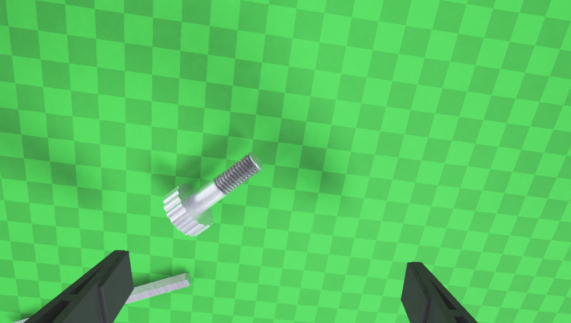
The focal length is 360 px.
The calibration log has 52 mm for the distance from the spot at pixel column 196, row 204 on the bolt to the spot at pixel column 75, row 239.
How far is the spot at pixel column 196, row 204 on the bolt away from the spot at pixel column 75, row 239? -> 52 mm
